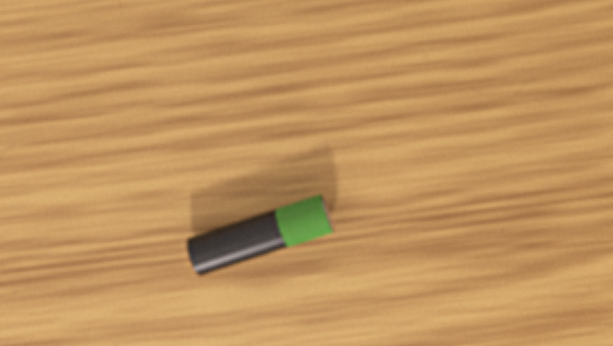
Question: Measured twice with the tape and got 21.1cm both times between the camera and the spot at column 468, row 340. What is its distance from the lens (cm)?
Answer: 21.1 centimetres

